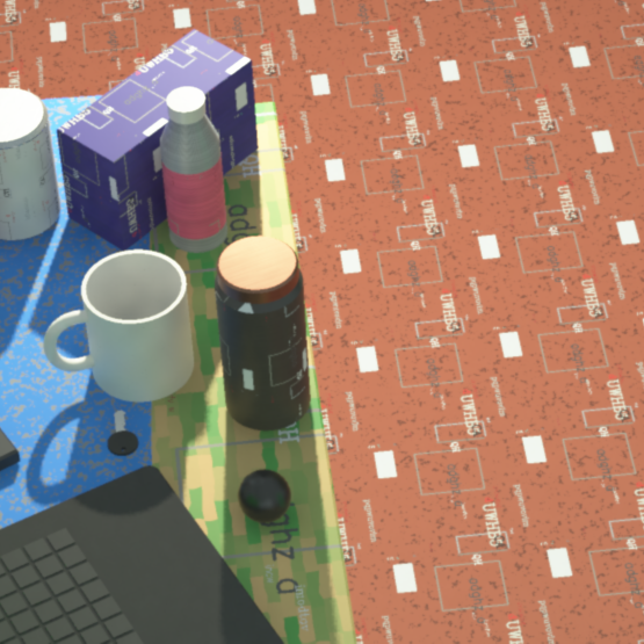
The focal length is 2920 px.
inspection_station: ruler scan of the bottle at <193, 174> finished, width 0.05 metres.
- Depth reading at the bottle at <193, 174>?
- 2.52 metres.
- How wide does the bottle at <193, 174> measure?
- 0.05 metres.
